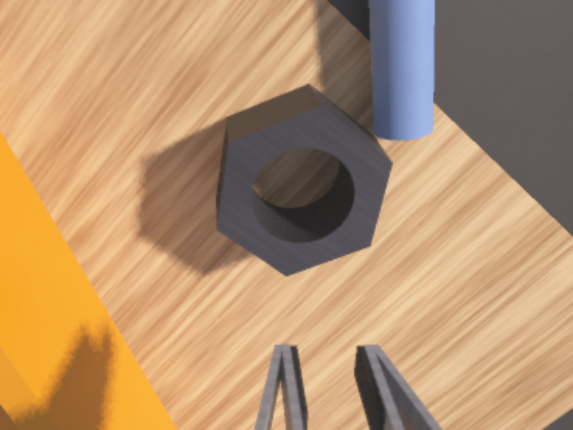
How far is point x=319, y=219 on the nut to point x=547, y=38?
0.071 metres
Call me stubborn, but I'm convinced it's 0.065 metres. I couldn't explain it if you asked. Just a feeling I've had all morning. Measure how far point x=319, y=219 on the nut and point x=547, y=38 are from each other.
0.071 metres
